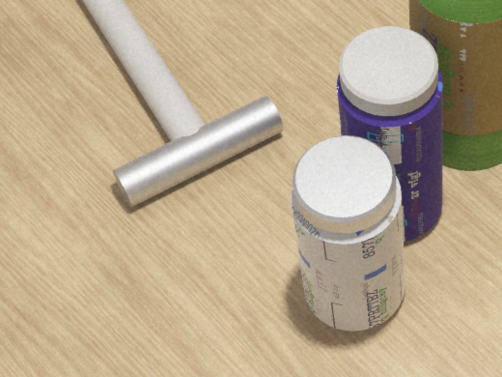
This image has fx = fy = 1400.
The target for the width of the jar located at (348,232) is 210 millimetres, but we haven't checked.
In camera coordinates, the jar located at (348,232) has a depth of 754 millimetres.
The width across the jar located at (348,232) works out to 59 millimetres.
